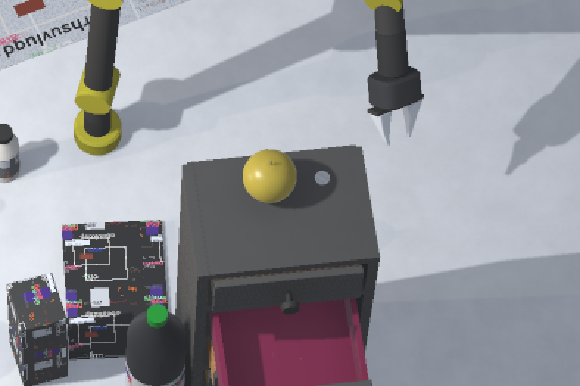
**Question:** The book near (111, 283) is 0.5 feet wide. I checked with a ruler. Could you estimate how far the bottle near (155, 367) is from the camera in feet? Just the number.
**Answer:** 17.3

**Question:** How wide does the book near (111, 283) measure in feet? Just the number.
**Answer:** 0.5

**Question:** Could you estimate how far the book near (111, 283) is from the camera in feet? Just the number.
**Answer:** 18.2

